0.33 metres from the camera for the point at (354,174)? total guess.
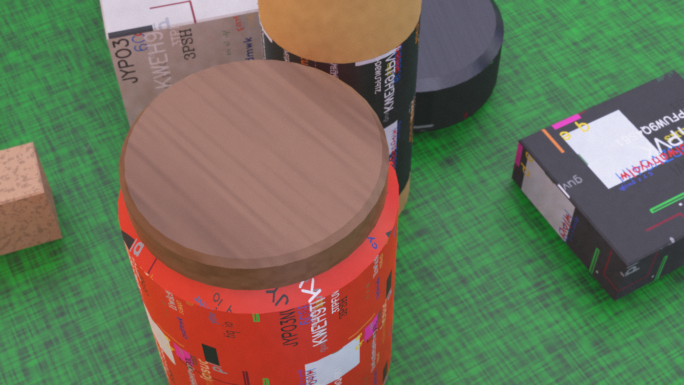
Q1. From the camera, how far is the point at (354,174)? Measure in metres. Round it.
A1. 0.3 metres

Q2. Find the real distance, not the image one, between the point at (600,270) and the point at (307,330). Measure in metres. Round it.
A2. 0.16 metres

